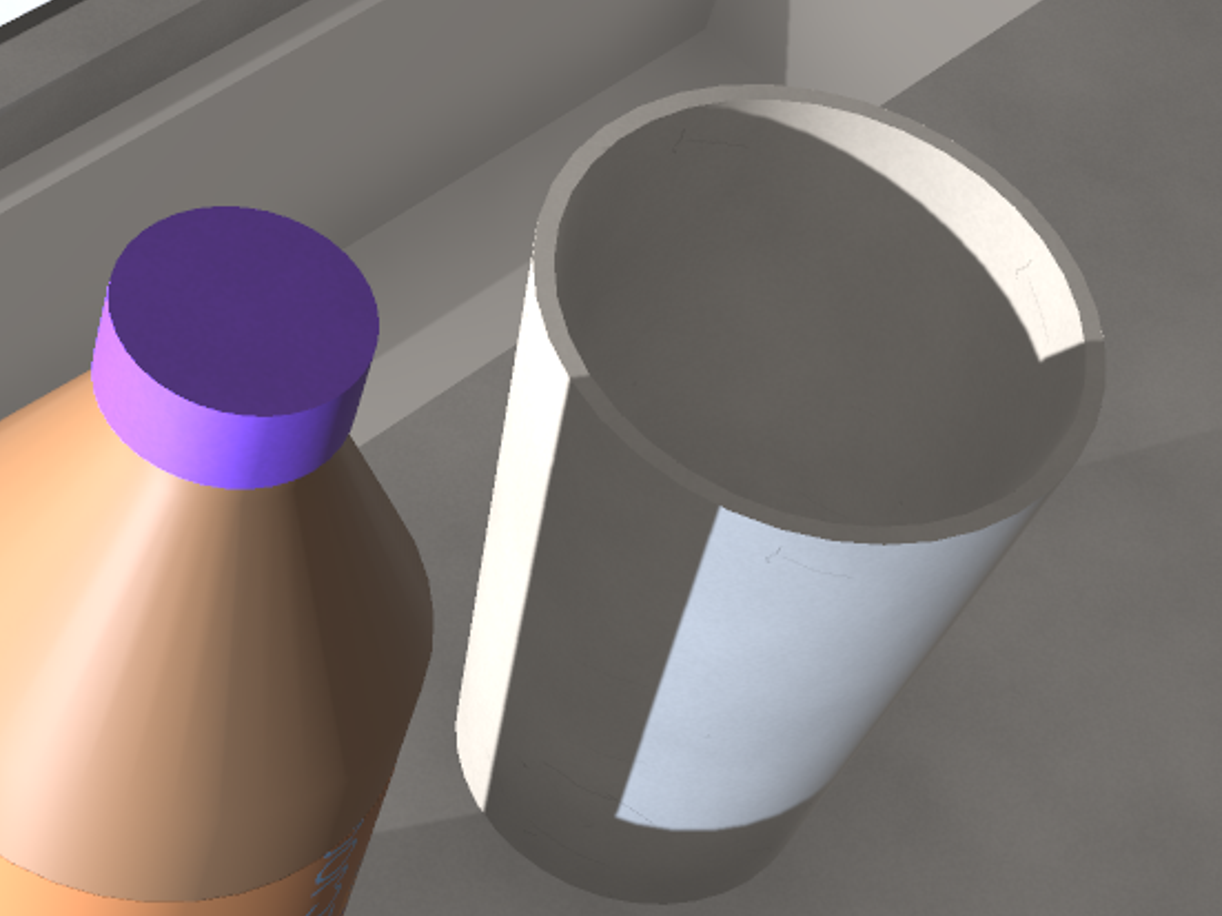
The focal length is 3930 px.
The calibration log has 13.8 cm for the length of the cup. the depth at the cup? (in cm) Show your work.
Actual span = 13.8 cm (as stated)
Endpoints: (724, 892), (854, 100)
Span in the image = √((854 - 724)² + (892 - 100)²) = 803 px
Distance = focal length · actual span / span in the image = 3930 · 13.8 / 803 = 67.5 cm
